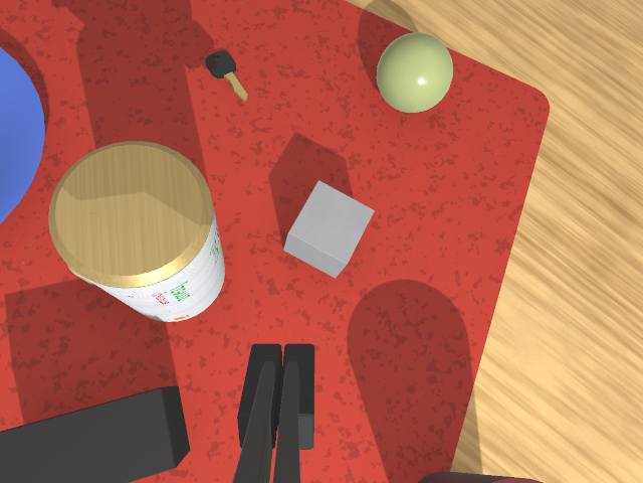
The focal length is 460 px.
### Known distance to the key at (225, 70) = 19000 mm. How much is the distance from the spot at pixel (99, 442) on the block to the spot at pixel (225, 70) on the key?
264 mm.

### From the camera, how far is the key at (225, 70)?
I think there's been a mix-up: it looks like 352 mm, not 19000 mm.

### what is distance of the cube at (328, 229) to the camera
287 mm.

